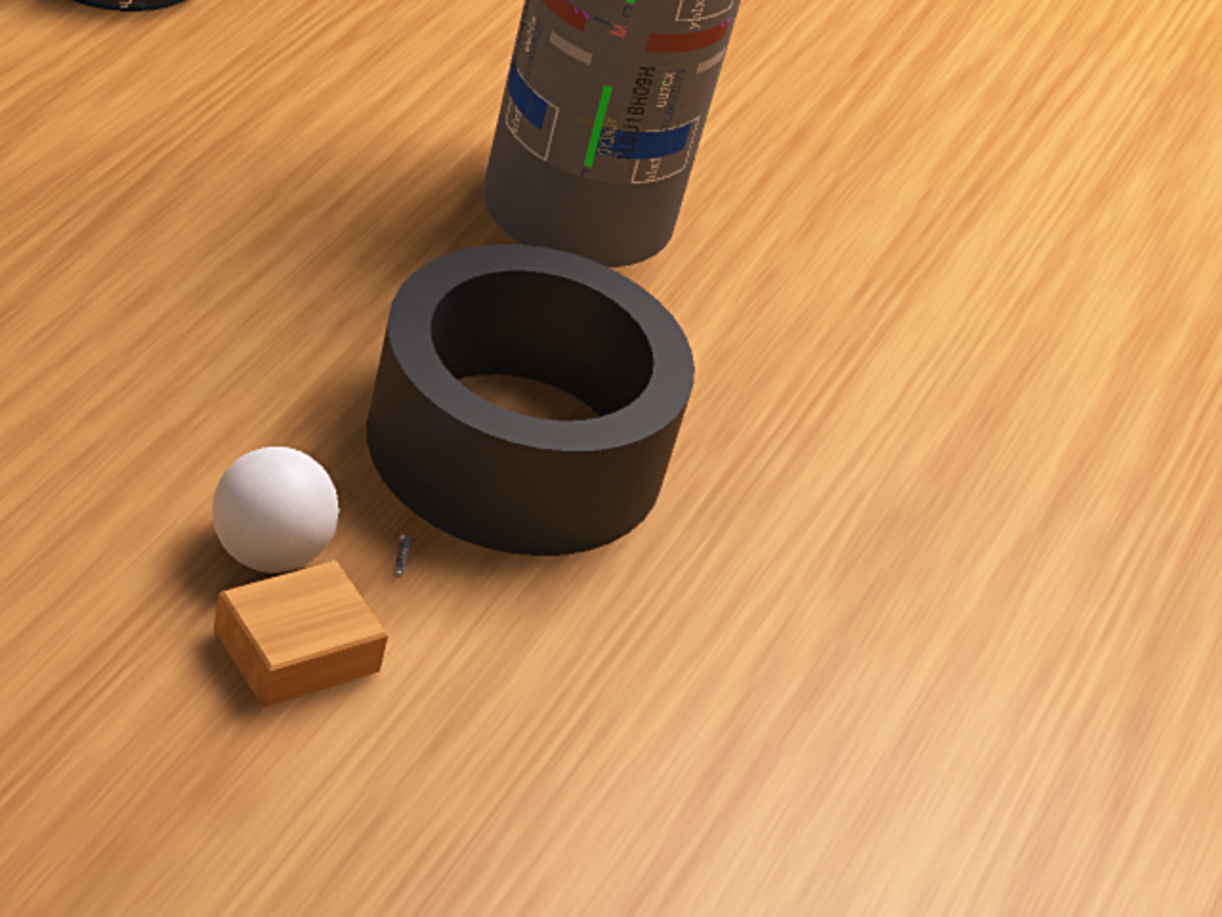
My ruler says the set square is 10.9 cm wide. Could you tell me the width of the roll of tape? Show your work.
Distance from the camera ≈ 88.5 cm
Edges: (379, 367), (677, 433)
Size in pixels = √((677 − 379)² + (433 − 367)²) = 305 px
Focal length ≈ 2680 px
Physical size = distance from the camera × size in pixels ÷ focal length = 88.5 × 305 ÷ 2680 = 10.1 cm
